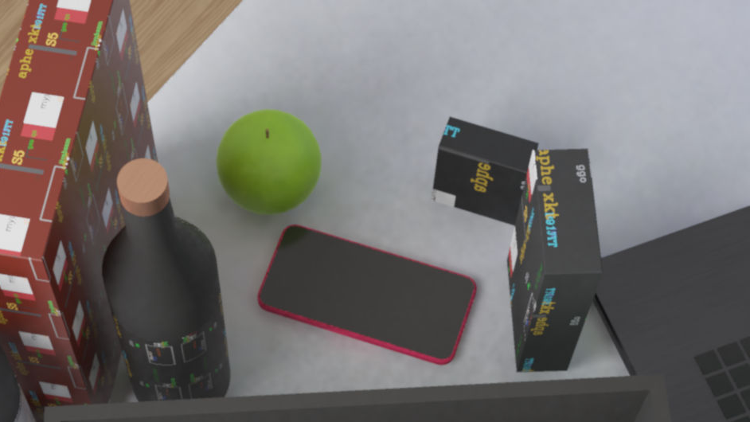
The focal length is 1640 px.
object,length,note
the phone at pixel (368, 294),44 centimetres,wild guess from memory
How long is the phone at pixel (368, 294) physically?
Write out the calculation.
Distance from the camera ≈ 126.4 cm
Opposite edges: (270, 263), (465, 324)
Size in the image = √((465 - 270)² + (324 - 263)²) = 204 px
Actual size = distance from the camera × size in the image / focal length = 126.4 × 204 / 1640 = 15.7 cm
